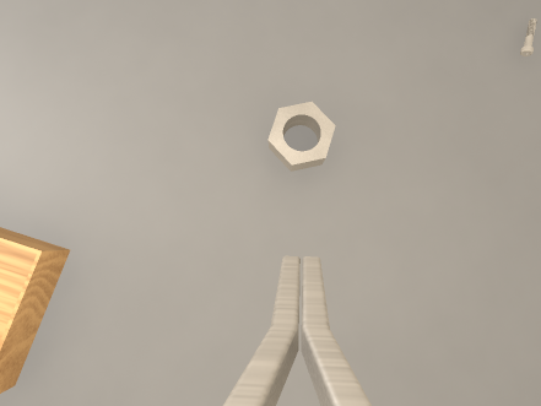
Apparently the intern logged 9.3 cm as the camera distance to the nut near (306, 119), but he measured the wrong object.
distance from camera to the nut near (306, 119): 22 cm
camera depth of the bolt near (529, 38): 22.8 cm
